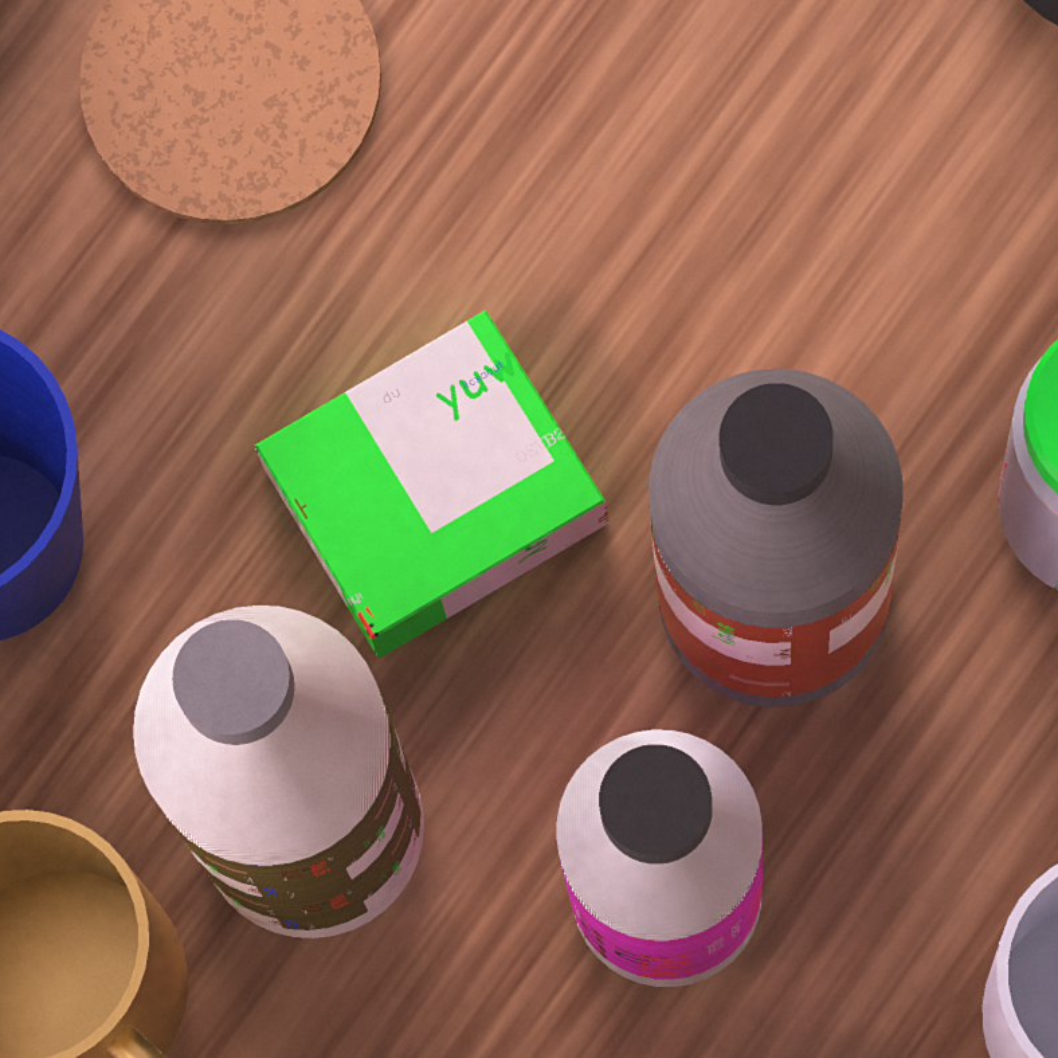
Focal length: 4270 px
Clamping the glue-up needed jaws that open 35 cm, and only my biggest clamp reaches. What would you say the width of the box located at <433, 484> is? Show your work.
Depth ≈ 127.7 cm
Opposite edges: (315, 552), (550, 414)
Apparent size = √((550 - 315)² + (552 - 414)²) = 273 px
True size = depth × apparent size / focal length = 127.7 × 273 / 4270 = 8.2 cm
